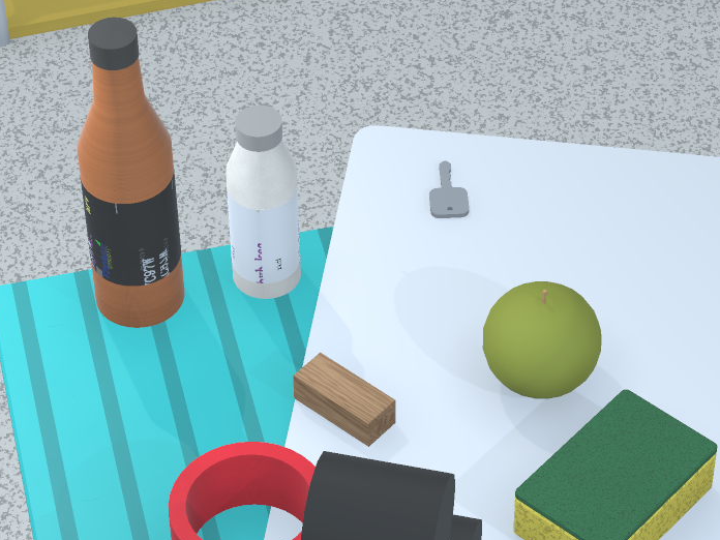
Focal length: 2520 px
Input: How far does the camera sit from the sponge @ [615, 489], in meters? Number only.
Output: 1.52
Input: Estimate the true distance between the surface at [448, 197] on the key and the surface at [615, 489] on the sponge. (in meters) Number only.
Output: 0.31
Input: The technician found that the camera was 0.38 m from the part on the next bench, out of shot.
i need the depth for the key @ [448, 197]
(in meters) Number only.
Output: 1.75
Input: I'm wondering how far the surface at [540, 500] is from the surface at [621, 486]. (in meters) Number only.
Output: 0.05
